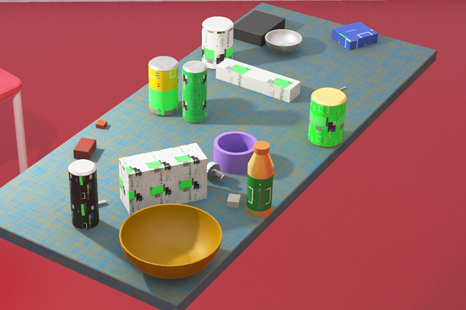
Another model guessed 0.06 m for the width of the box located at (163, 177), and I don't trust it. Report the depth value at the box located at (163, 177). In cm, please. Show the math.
Physical span ~ 10.7 cm
Edges: (158, 151), (168, 203)
Apparent span = sqrt((168 - 158)**2 + (203 - 151)**2) = 53 px
Focal length ~ 1100 px
Depth = focal length * physical span / apparent span = 1100 * 10.7 / 53 = 222.1 cm
